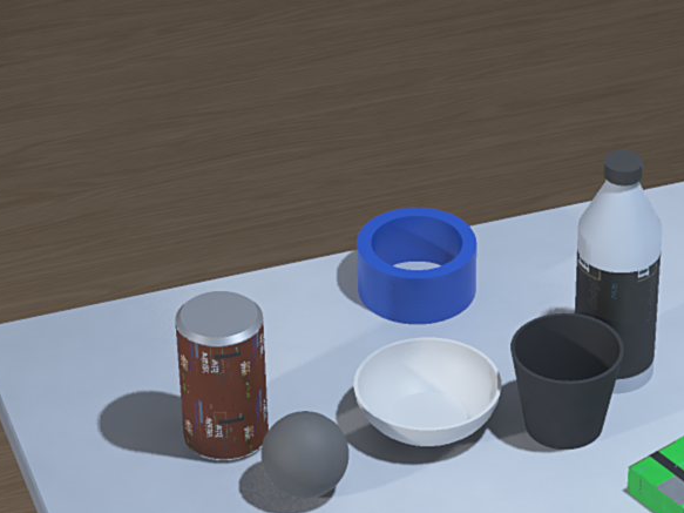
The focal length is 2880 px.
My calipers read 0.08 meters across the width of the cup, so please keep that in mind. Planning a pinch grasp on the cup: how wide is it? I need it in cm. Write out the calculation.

Physical size ≈ 8.0 cm (your figure)
So the width is 8.0 cm.
